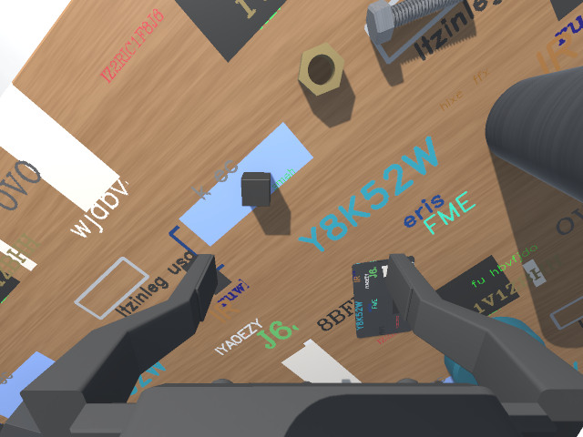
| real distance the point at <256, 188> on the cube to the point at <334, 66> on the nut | 91 millimetres |
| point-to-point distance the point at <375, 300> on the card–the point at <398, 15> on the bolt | 217 millimetres |
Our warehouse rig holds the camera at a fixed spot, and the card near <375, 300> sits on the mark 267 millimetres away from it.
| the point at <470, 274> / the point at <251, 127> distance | 226 millimetres |
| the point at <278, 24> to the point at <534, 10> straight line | 159 millimetres |
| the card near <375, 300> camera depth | 267 millimetres |
